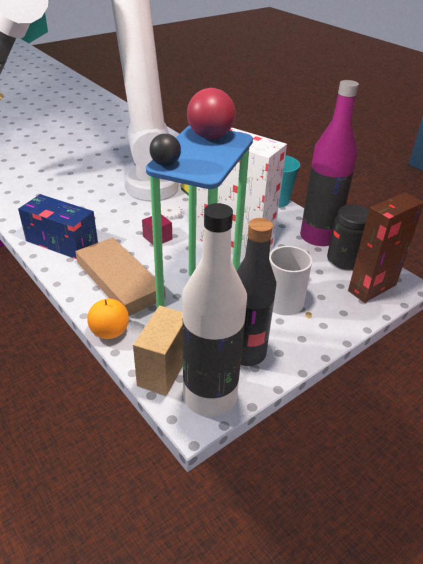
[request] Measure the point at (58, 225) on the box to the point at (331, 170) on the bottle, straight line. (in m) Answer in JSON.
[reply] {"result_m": 0.49}
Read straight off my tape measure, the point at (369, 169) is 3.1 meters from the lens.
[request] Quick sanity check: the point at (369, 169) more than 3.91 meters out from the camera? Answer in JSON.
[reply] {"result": false}
